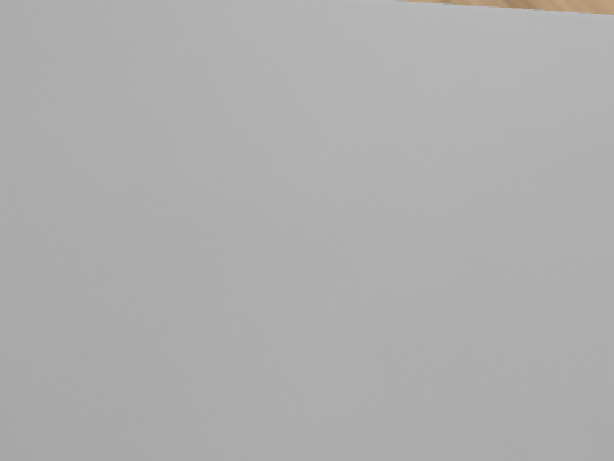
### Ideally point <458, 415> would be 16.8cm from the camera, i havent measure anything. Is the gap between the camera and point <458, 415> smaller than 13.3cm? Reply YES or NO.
YES

